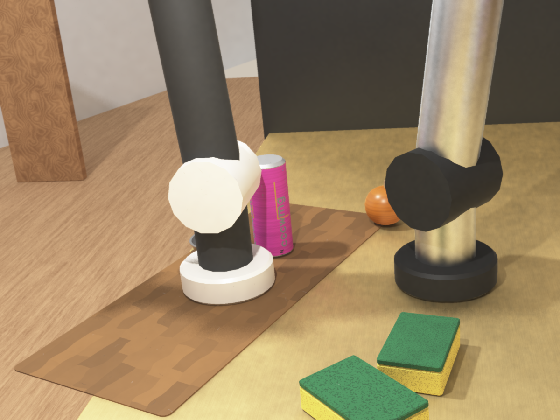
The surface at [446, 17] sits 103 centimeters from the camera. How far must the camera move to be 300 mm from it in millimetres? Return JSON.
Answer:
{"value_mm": 730}
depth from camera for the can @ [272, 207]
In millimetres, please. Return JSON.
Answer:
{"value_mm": 1325}
